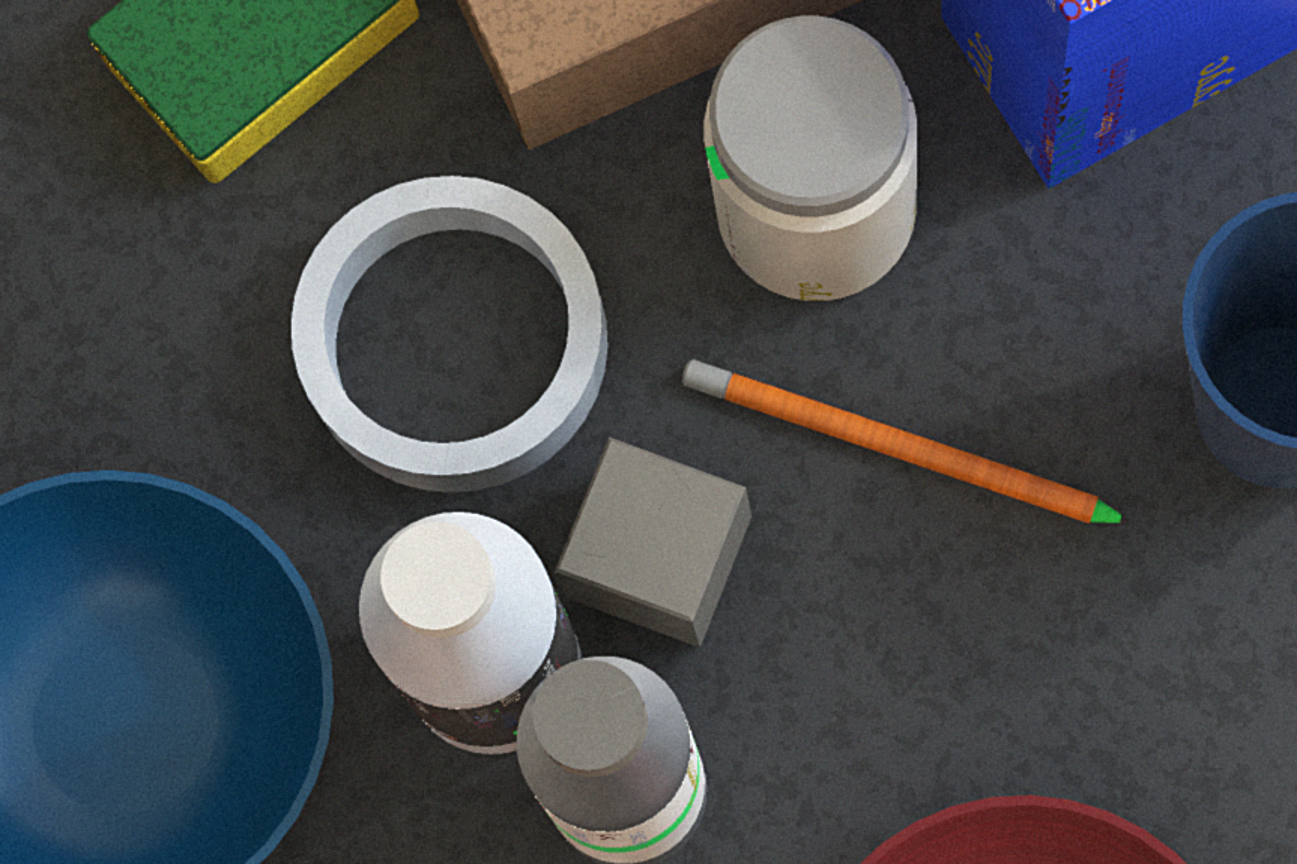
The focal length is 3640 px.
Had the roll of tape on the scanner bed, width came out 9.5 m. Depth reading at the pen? Roughly 114.1 cm.
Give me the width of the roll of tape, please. About 9.5 cm, going by the photo. Is 9.5 m a typo?
